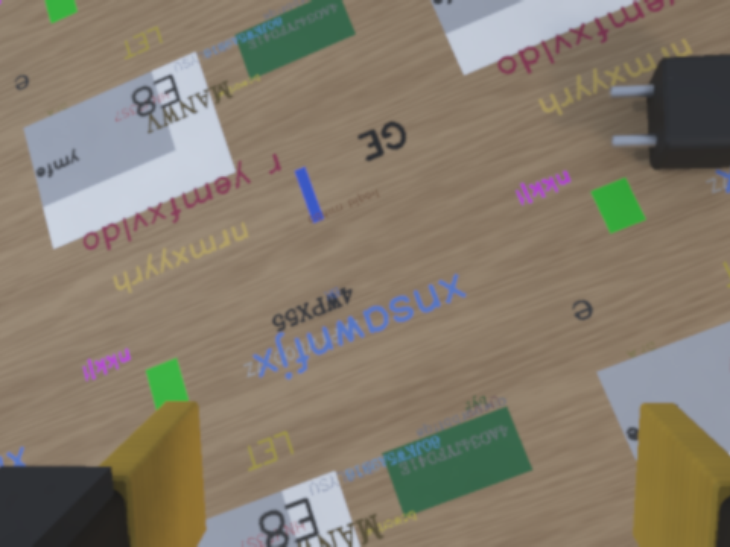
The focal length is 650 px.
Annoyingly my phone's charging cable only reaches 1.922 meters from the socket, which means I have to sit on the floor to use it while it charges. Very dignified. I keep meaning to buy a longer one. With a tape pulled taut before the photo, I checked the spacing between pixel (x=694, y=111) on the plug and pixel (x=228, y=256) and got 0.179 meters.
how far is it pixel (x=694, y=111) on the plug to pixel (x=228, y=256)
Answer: 0.179 meters
